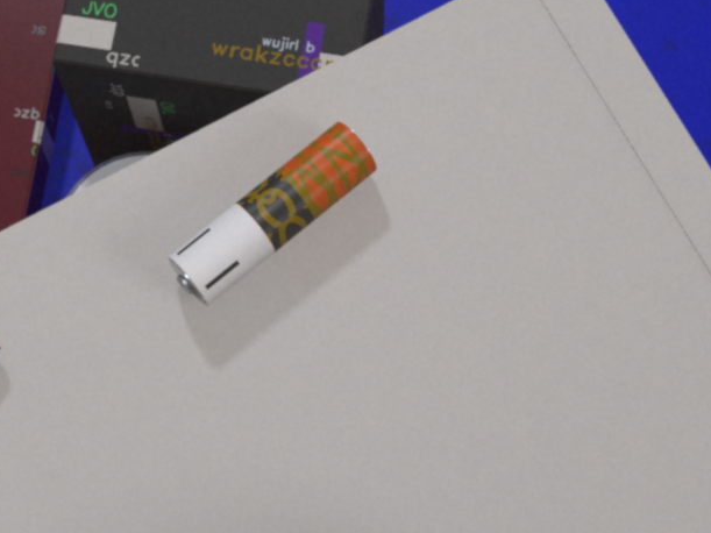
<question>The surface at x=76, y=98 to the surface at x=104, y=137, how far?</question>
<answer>Approximately 1.4 inches</answer>
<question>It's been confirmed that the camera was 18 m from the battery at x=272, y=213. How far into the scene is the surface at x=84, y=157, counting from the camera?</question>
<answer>Approximately 31.7 inches</answer>
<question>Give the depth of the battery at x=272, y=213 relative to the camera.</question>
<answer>That 18 m doesn't fit this picture. I'd estimate 17.9 inches.</answer>
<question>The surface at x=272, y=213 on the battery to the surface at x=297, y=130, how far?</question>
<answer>Approximately 1.1 inches</answer>
